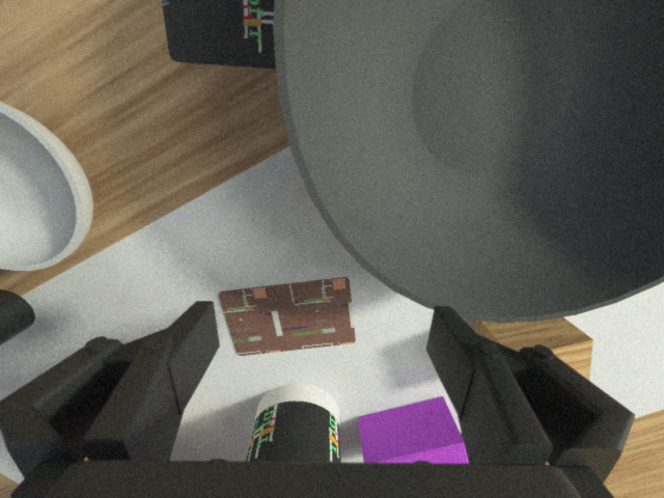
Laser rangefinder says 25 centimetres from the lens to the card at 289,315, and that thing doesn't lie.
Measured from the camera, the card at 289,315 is 25 centimetres away.
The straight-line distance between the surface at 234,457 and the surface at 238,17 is 42.4 centimetres.
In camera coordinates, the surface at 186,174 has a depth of 20.2 centimetres.
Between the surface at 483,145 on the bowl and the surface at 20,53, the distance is 30.9 centimetres.
